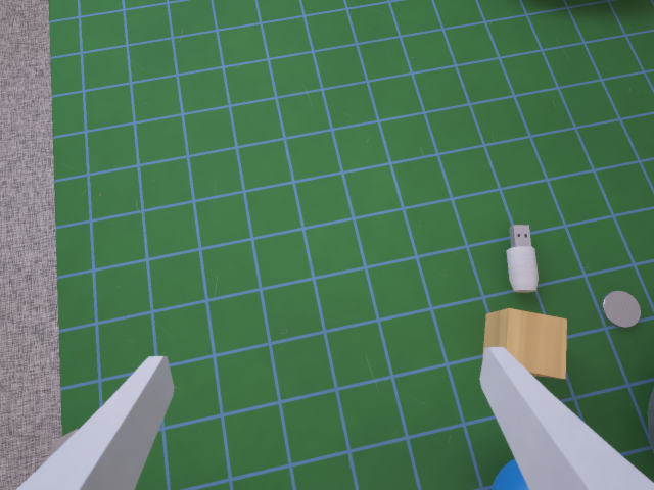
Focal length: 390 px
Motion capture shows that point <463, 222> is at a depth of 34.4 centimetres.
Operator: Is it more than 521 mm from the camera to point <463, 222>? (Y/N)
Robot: N.
